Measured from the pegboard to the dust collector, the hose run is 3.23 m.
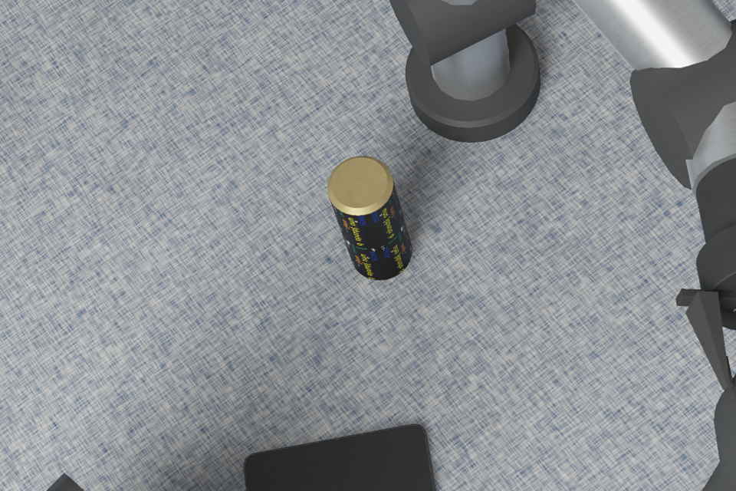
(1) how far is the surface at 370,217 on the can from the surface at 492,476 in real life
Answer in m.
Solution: 0.23 m.
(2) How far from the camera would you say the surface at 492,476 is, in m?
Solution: 1.47 m.
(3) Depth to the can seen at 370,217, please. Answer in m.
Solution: 1.45 m.
